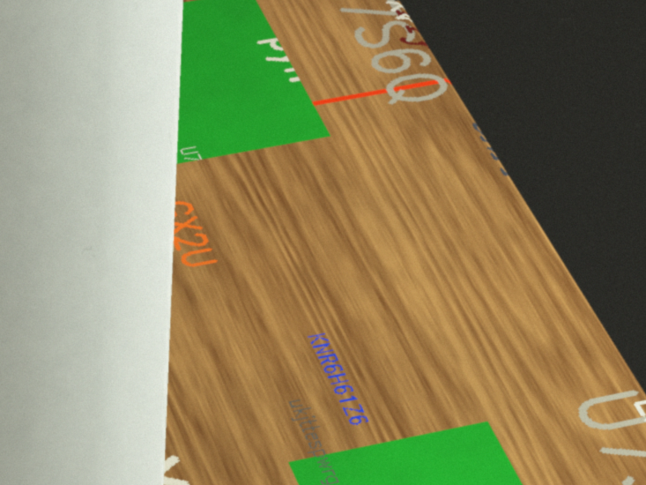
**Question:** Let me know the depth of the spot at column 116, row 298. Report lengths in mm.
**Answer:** 421

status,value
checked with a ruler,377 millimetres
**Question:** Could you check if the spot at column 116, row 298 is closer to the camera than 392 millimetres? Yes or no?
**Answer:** Yes

